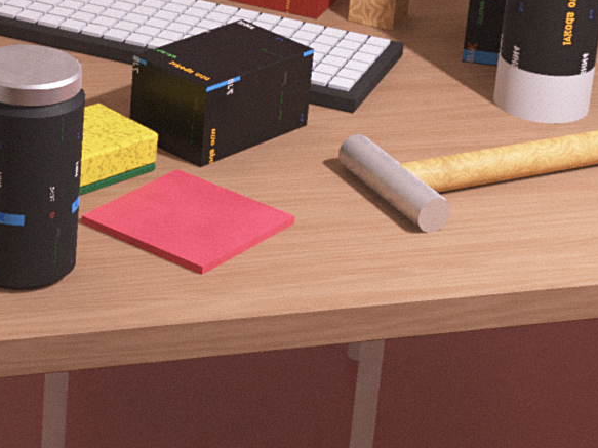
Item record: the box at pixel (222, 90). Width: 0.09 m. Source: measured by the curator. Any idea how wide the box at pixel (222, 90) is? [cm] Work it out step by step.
Real size = 9.0 cm (given)
So the width is 9.0 cm.
